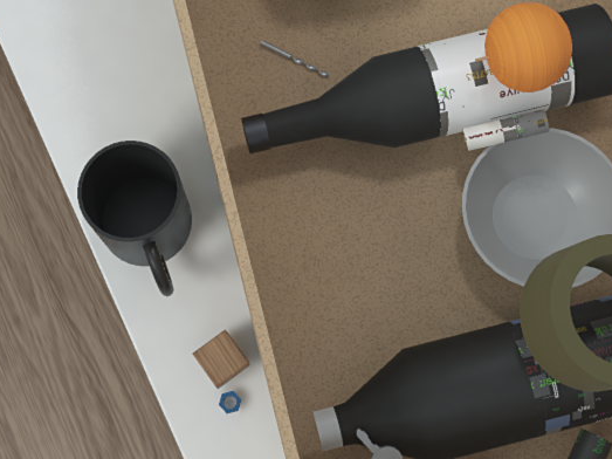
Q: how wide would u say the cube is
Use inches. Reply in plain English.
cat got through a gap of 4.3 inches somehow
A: Just about 1.2 inches.
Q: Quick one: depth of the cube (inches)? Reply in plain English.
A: It's about 35 inches away.
